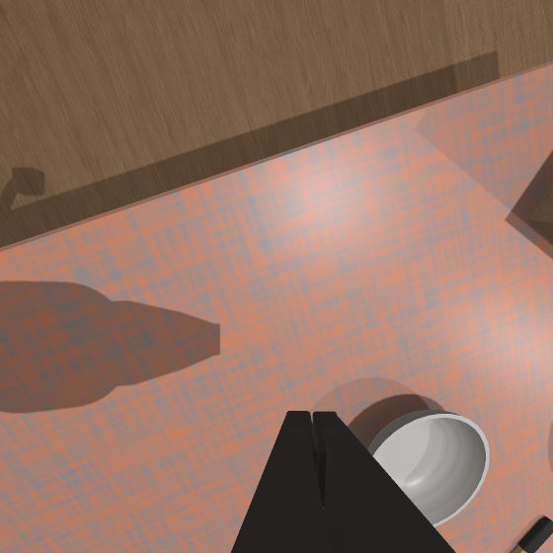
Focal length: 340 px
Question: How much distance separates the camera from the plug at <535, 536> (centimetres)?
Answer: approximately 30.2 centimeters

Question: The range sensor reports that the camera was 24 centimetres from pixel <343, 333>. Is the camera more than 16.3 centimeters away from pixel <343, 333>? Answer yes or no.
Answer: yes

